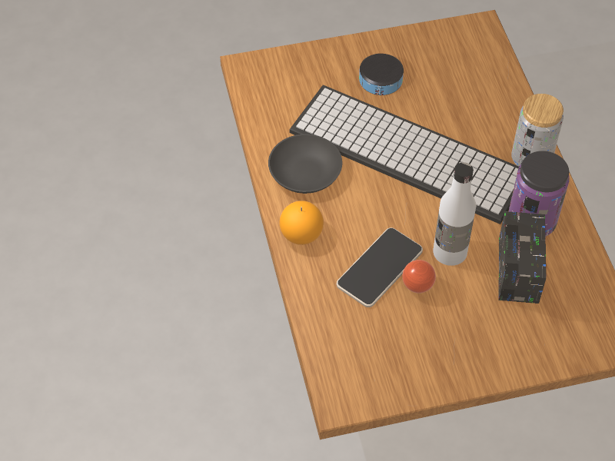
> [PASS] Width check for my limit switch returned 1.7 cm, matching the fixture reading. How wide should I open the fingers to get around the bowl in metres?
about 0.13 metres
